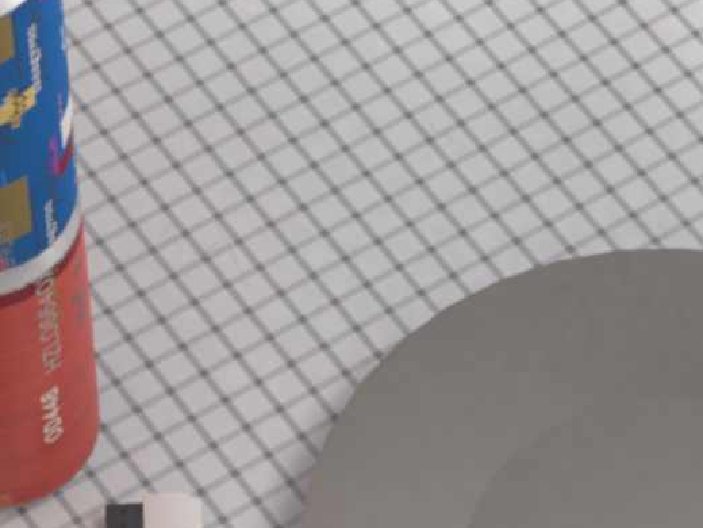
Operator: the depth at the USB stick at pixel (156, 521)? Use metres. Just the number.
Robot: 1.39
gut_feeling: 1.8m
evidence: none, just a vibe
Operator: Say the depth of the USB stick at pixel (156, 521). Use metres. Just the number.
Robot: 1.39
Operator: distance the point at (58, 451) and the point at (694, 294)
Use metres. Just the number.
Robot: 0.21
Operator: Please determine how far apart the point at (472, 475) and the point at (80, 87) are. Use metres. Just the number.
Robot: 0.21
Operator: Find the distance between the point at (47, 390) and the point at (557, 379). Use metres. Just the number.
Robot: 0.17
